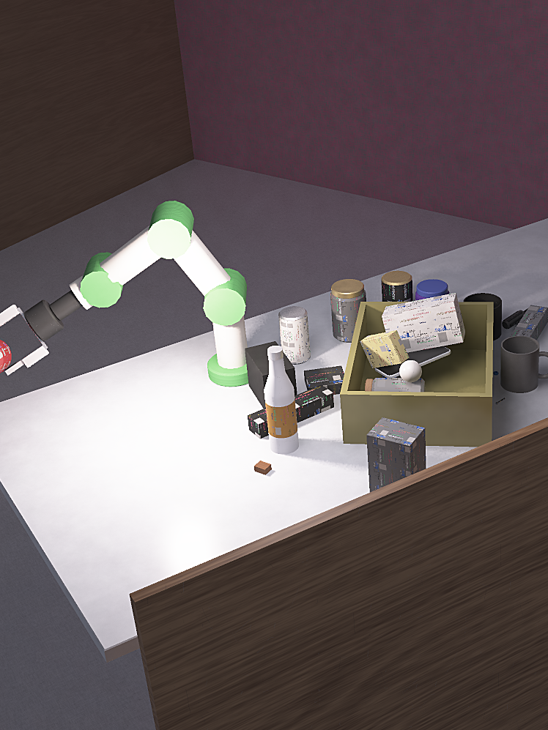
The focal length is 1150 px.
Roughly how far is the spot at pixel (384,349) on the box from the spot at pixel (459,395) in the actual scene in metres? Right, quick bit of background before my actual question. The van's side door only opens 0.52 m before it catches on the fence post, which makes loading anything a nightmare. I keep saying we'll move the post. around 0.25 m
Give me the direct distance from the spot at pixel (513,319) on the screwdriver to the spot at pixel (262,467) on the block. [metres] around 0.79 m
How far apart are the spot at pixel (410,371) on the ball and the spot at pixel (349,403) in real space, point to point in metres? around 0.16 m
